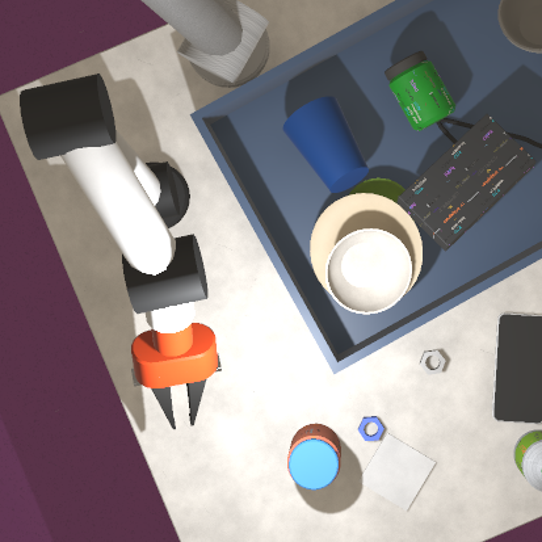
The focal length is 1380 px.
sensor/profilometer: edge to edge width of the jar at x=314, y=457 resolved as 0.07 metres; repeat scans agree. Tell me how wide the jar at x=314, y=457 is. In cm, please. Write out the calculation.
Real size = 7.0 cm (as stated)
So the width is 7.0 cm.
